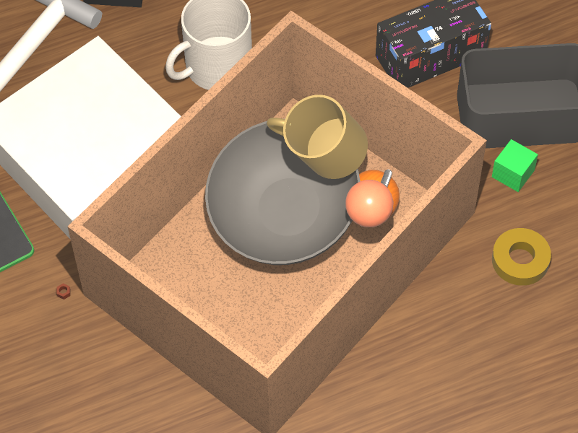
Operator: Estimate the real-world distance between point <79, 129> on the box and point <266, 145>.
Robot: 0.8 feet
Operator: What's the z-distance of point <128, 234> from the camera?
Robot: 6.8 feet
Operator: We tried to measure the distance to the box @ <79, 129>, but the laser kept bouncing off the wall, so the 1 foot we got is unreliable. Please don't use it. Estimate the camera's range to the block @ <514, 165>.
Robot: 7.1 feet
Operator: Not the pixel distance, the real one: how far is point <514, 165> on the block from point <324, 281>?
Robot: 0.9 feet
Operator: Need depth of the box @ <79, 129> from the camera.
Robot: 7.1 feet
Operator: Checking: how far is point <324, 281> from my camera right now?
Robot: 6.9 feet
